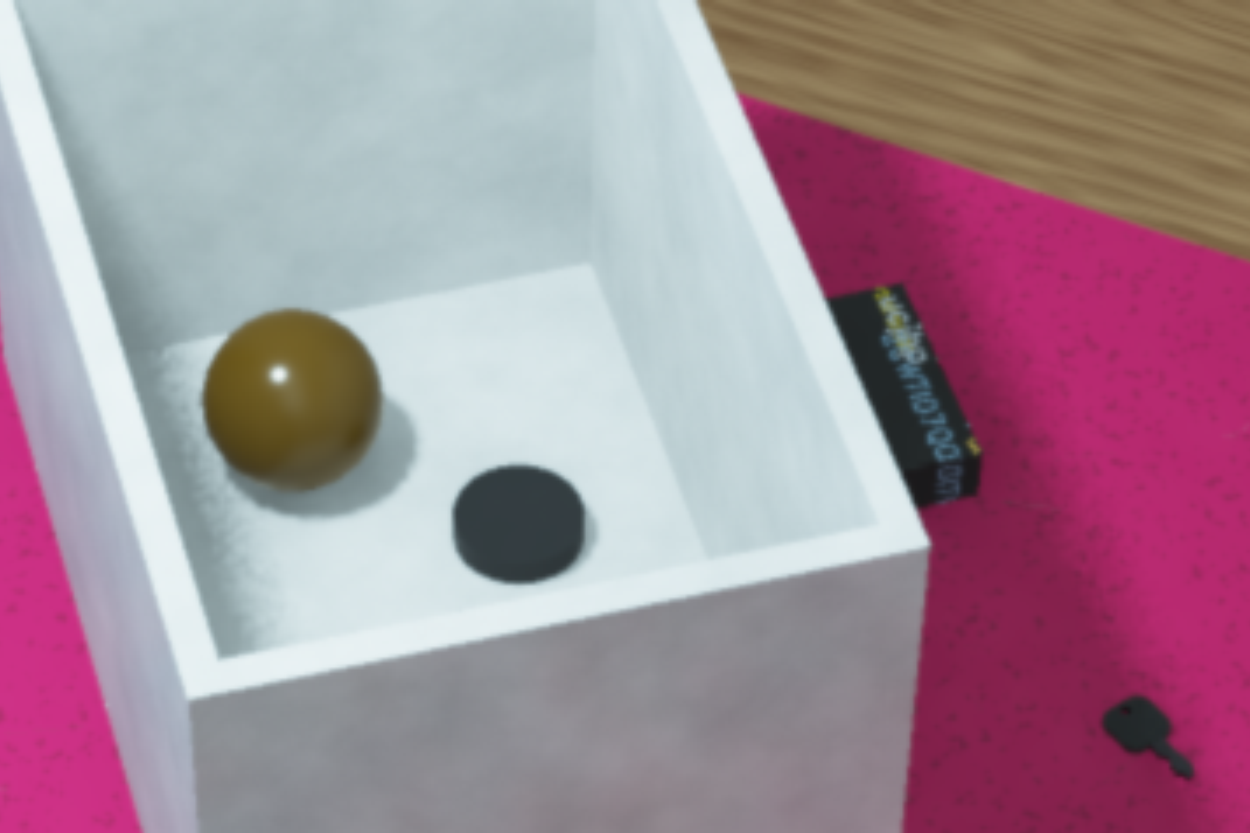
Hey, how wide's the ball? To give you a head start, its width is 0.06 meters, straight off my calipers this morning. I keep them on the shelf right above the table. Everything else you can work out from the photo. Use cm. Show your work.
Real span = 6.0 cm (as stated)
So the width is 6.0 cm.
